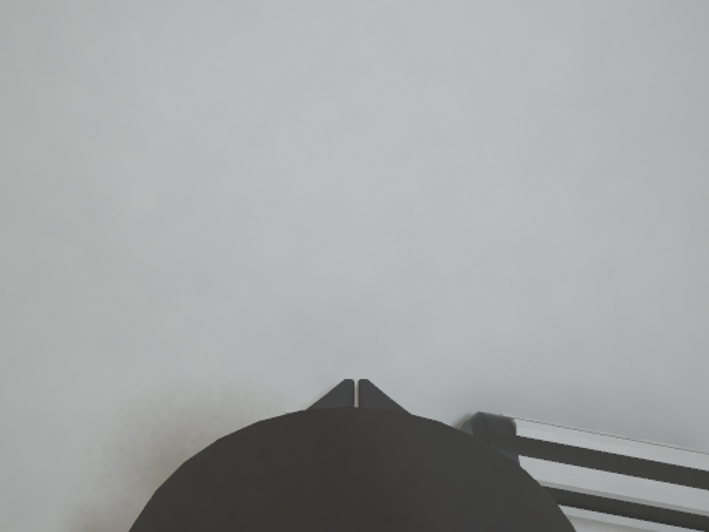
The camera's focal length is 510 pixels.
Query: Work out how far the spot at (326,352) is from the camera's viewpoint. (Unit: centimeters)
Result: 14 cm
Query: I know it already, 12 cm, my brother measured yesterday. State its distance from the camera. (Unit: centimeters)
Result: 12 cm
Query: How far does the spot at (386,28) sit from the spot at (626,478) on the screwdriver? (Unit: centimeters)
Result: 10 cm
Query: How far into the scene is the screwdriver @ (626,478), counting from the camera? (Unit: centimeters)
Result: 11 cm
